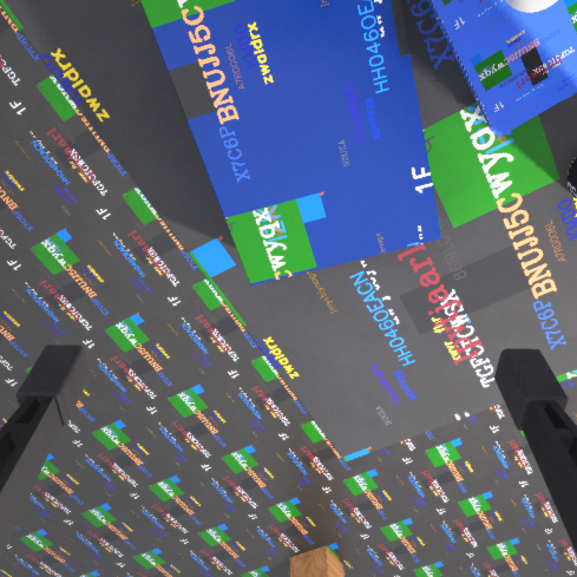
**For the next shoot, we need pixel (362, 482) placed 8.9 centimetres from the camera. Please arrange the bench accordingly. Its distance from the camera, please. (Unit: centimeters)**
166.8

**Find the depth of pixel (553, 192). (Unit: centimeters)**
44.9

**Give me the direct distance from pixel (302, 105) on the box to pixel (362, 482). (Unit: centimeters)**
149.5

